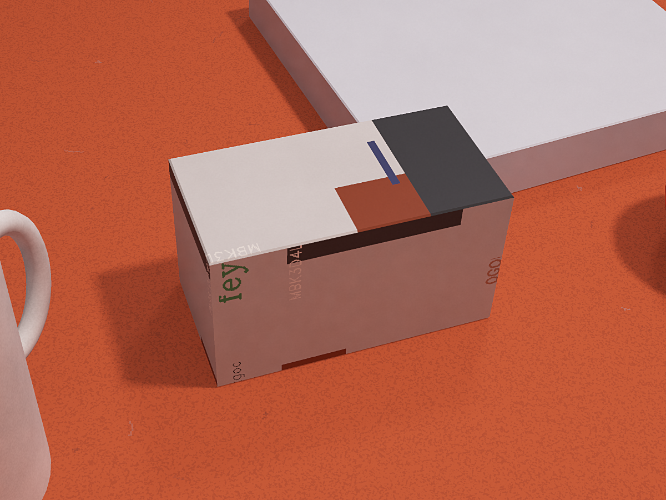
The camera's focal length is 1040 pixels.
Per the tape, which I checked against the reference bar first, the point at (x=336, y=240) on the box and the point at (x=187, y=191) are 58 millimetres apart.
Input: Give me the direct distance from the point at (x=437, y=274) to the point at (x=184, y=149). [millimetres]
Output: 162
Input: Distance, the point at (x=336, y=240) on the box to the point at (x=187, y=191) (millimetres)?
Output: 58
